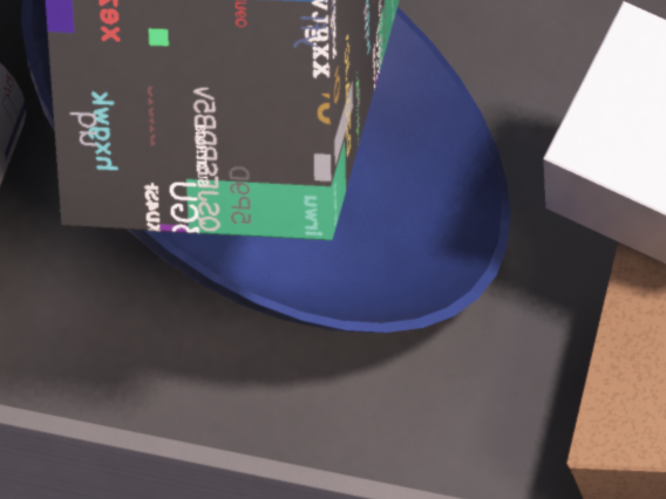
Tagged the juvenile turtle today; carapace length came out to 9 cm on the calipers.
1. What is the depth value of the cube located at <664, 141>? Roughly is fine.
77 cm
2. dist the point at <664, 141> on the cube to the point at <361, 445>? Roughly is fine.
12 cm
